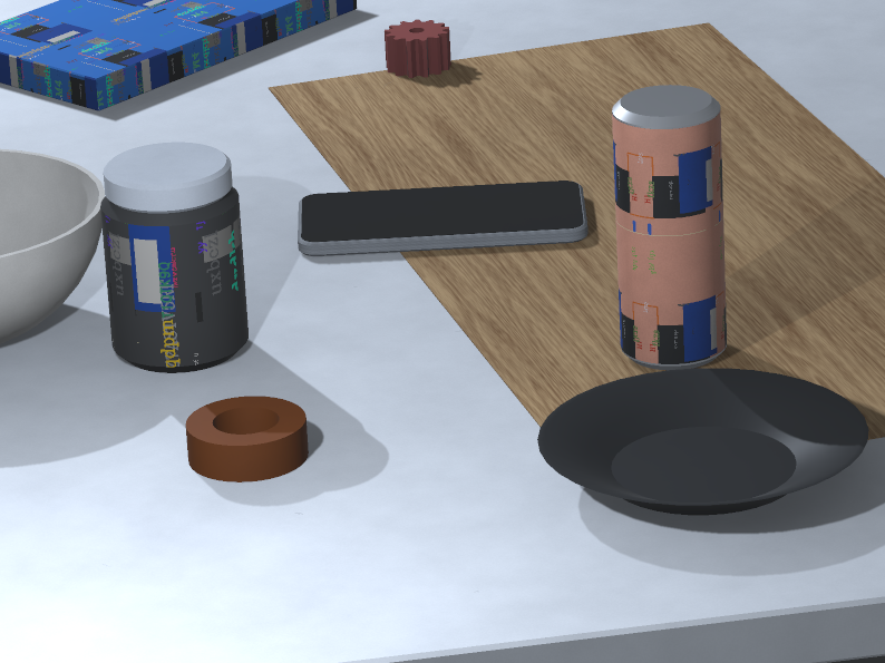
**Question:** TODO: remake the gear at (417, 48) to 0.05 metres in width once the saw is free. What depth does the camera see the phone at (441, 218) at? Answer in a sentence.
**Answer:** The phone at (441, 218) is at a depth of 2.37 metres.

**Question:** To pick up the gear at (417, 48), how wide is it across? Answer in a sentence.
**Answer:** For the gear at (417, 48), the width is 0.04 metres.

